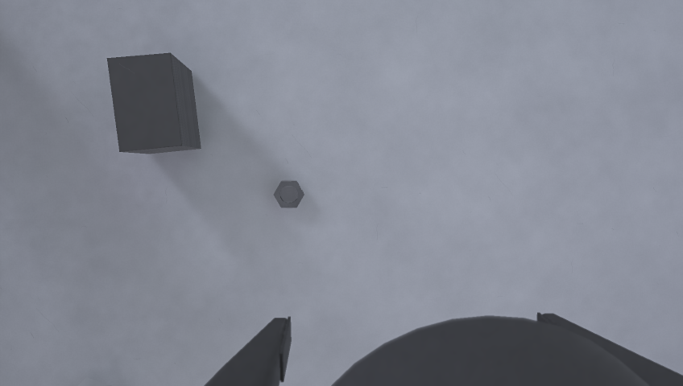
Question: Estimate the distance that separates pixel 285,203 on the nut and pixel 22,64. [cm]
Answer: 20.5

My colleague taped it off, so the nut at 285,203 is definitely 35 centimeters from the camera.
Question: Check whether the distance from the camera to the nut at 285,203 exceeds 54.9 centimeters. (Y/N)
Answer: N

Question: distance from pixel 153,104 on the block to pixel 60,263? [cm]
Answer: 14.7

